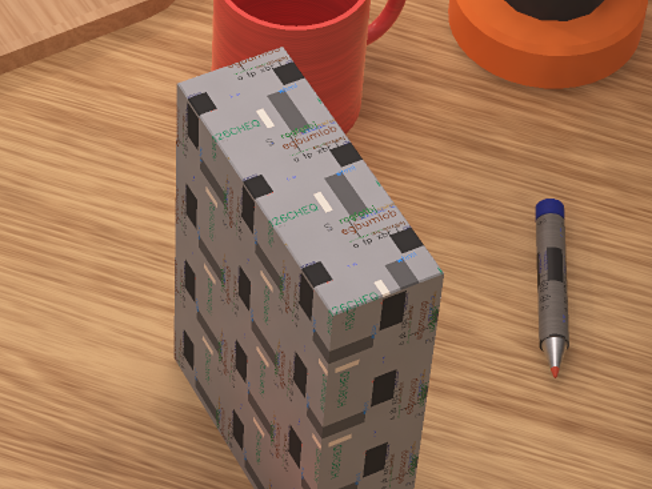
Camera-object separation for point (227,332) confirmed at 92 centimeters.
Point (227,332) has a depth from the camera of 92 centimeters.
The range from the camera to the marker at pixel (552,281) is 101 centimeters.
